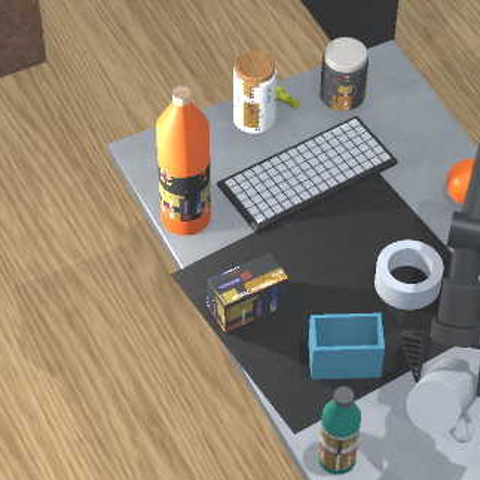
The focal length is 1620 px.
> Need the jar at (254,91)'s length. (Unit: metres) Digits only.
0.15
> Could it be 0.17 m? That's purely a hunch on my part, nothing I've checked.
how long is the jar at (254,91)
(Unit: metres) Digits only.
0.15
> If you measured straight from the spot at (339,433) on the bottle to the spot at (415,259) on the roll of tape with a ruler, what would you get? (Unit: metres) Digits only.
0.45
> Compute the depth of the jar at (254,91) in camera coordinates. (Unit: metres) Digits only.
2.86
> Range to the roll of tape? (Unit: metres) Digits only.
2.76
